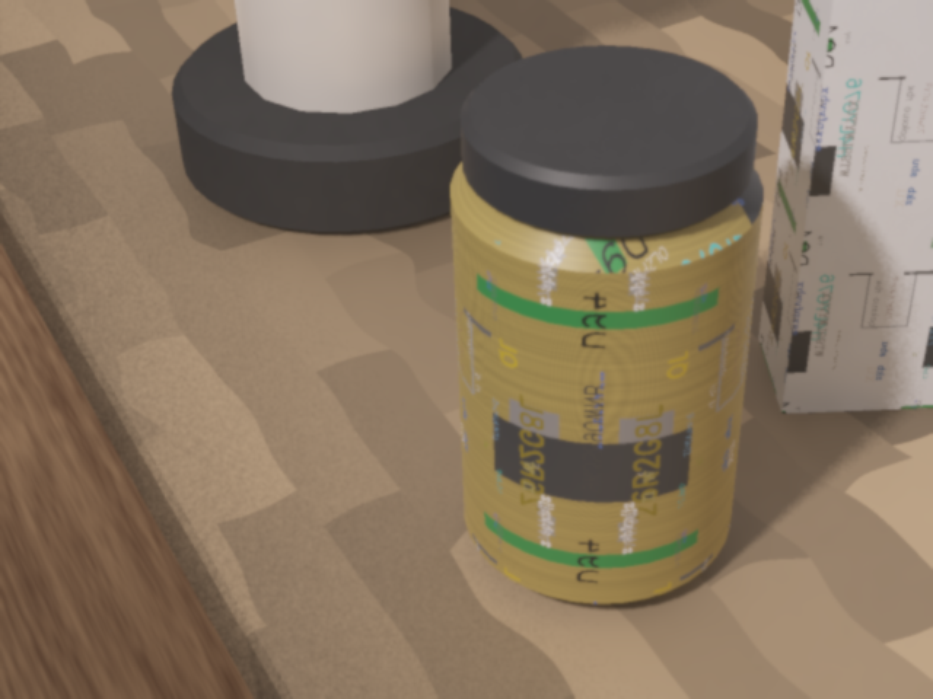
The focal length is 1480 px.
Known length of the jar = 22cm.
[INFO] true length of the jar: 22cm
